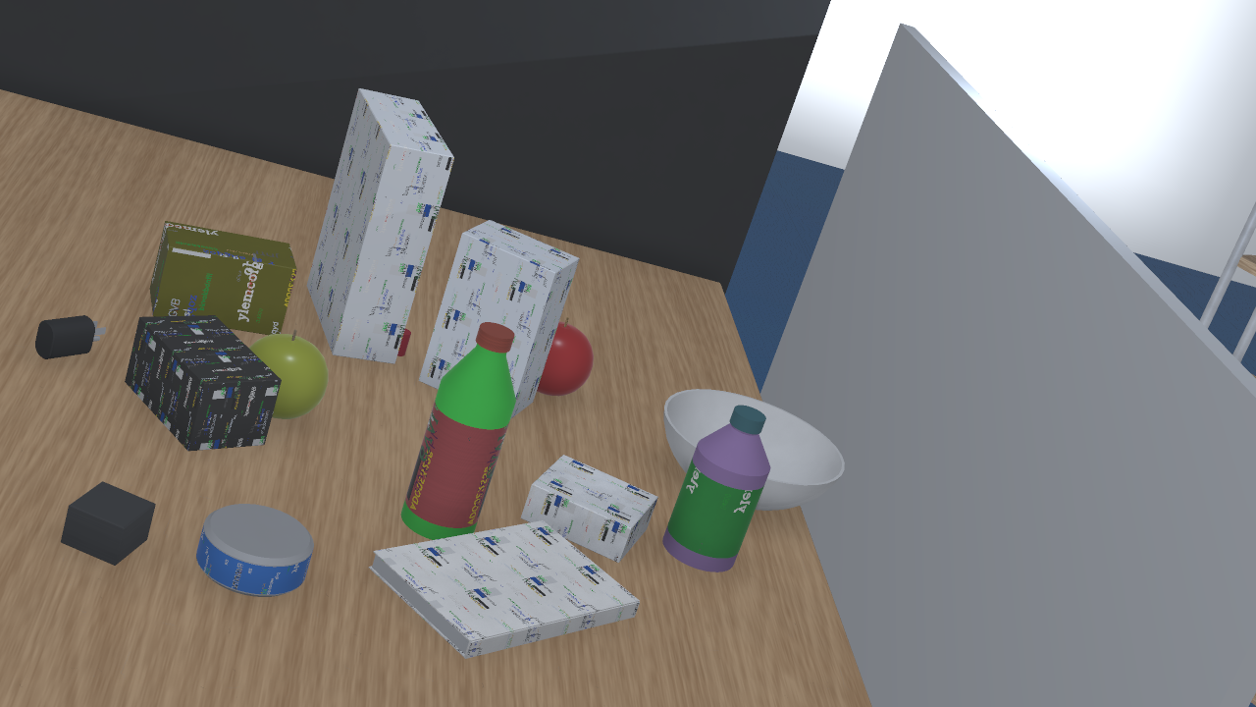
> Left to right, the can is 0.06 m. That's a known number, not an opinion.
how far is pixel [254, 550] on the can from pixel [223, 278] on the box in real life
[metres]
Around 0.34 m
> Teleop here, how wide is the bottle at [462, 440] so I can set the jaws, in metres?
Around 0.05 m
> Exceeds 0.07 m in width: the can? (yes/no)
No
